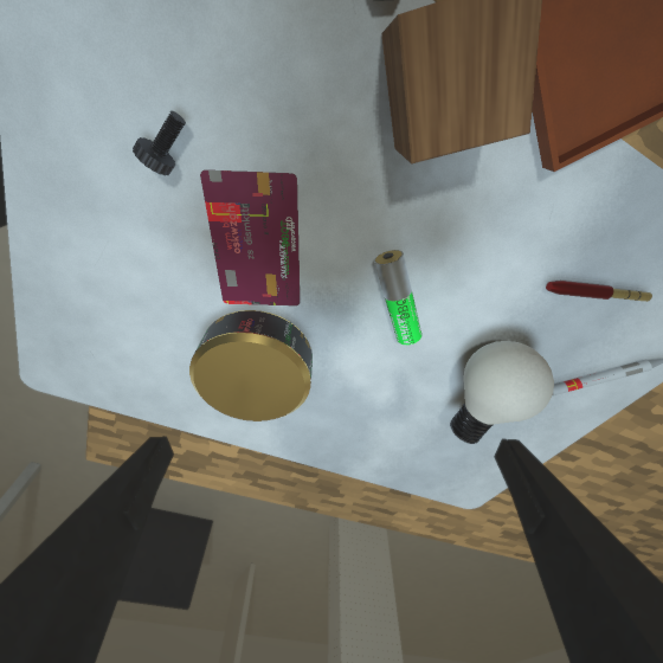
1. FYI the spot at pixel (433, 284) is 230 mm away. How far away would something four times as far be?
920 mm
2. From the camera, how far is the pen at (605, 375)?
270 mm
